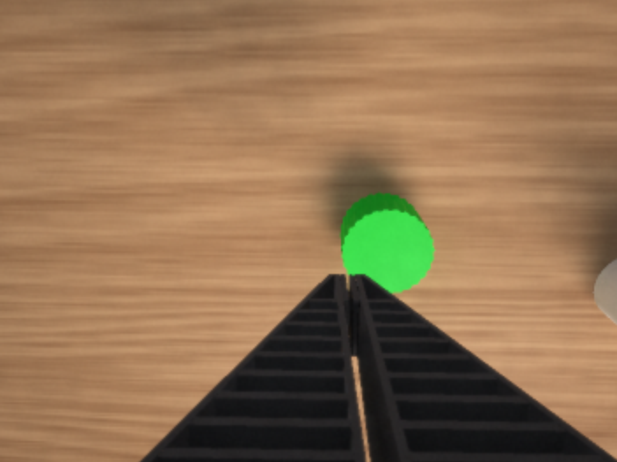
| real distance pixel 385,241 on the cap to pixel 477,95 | 7 cm |
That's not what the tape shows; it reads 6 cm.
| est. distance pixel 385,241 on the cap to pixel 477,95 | 6 cm |
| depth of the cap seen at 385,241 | 14 cm |
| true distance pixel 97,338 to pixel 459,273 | 15 cm |
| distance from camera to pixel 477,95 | 14 cm |
